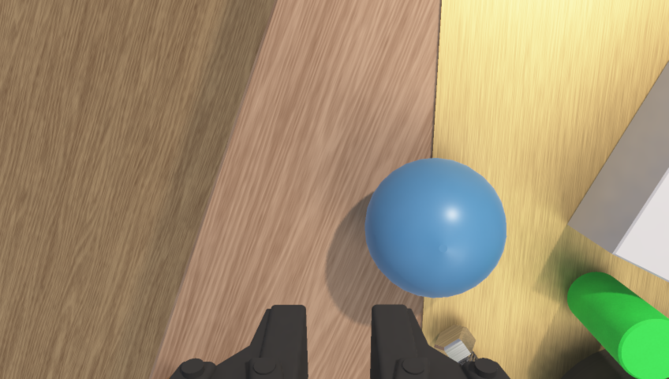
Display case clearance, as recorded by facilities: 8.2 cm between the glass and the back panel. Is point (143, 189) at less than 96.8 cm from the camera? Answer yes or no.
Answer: no
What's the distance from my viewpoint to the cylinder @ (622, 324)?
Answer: 21.2 cm
